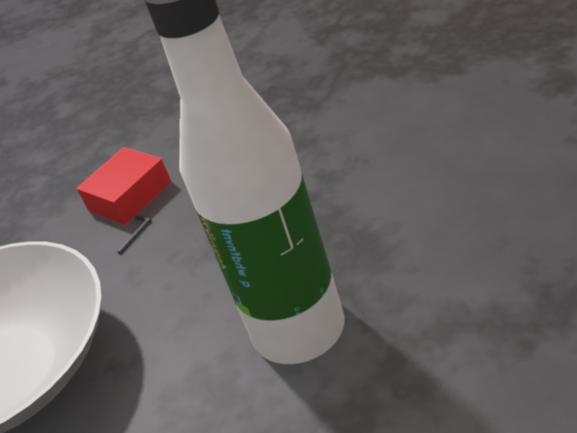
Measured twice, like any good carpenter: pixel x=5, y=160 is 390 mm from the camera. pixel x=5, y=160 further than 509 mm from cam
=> No
